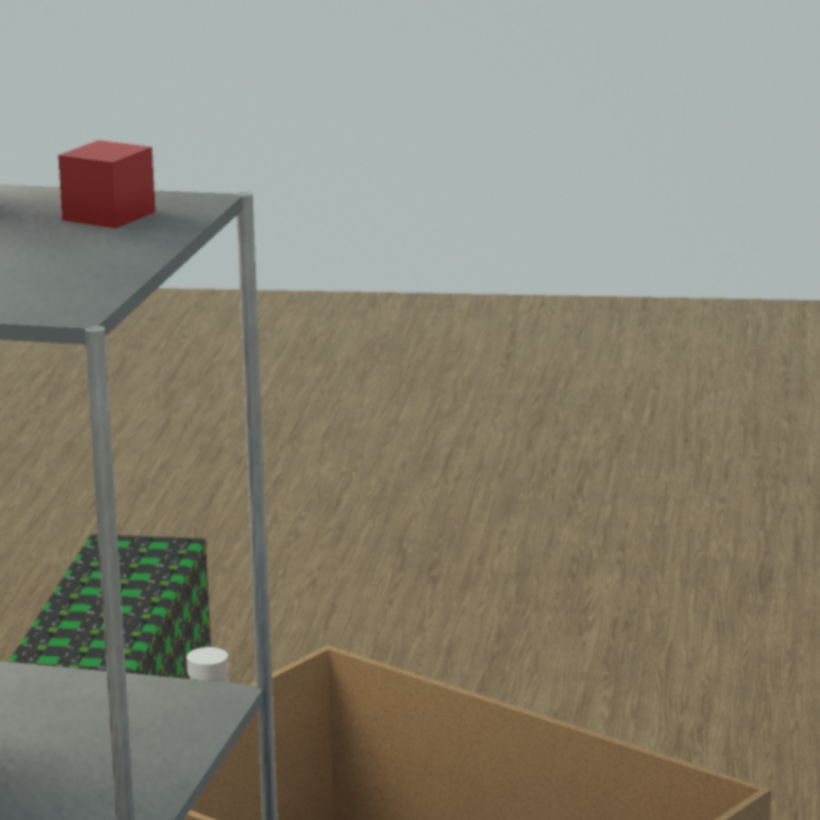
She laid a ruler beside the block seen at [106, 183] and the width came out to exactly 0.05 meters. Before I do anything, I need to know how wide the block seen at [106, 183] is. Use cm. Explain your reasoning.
Real size = 5.0 cm (from the question)
Answer: 5.0 cm
